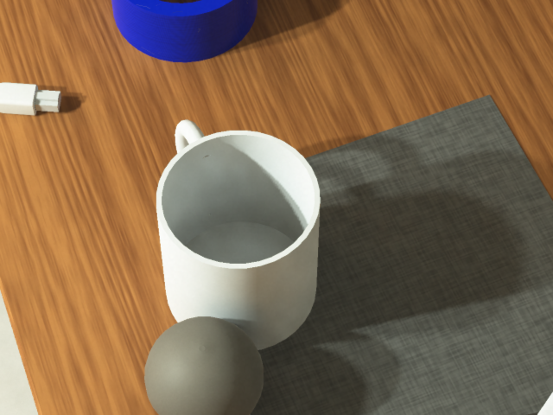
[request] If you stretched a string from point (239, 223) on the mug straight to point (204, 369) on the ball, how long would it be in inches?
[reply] approximately 5.7 inches
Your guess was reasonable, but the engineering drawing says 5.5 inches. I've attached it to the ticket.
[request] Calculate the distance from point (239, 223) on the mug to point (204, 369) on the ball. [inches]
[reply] 5.5 inches
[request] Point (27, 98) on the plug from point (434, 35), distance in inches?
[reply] approximately 10.3 inches
